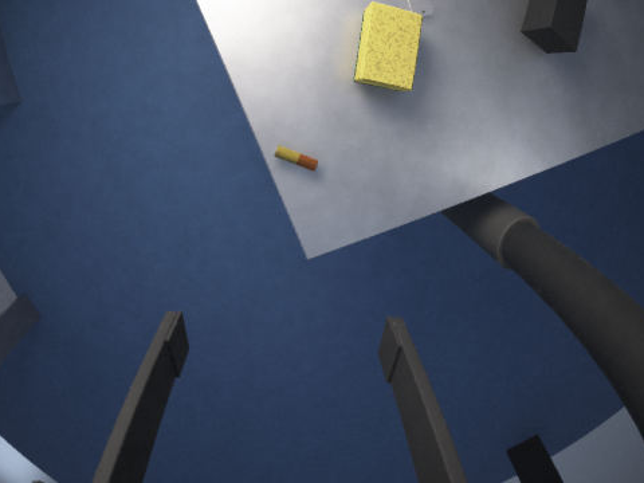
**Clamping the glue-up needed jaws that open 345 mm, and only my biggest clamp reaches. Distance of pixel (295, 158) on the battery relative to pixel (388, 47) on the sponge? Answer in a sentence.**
The straight-line distance between pixel (388, 47) on the sponge and pixel (295, 158) on the battery is 163 mm.

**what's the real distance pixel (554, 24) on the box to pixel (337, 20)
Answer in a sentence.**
The 3D distance between pixel (554, 24) on the box and pixel (337, 20) comes to 274 mm.

